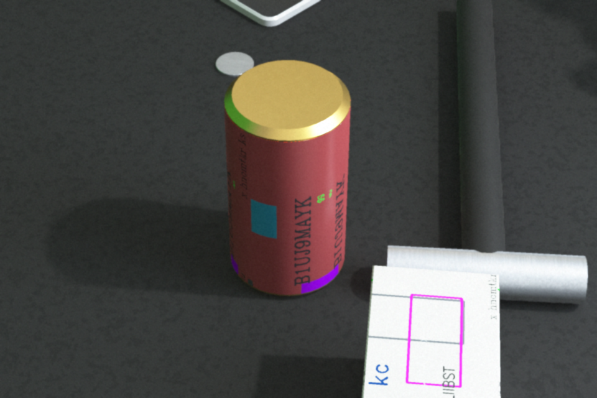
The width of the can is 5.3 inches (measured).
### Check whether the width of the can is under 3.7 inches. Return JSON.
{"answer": false}

